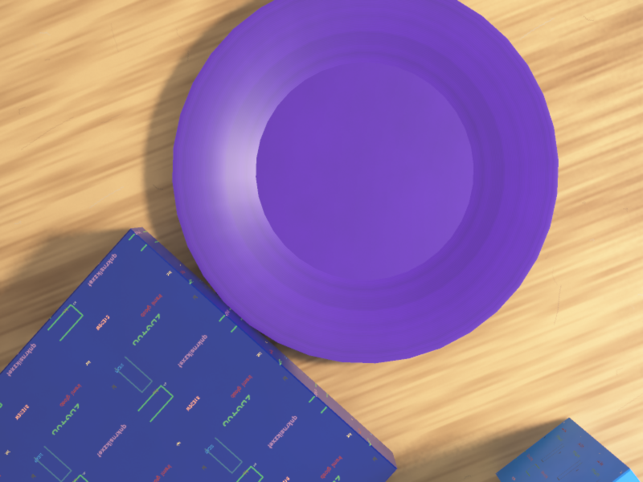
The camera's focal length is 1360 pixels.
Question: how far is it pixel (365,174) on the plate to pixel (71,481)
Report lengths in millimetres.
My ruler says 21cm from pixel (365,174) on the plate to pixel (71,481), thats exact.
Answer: 210mm

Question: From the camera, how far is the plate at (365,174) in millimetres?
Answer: 693mm

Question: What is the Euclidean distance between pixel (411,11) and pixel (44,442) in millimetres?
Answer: 278mm

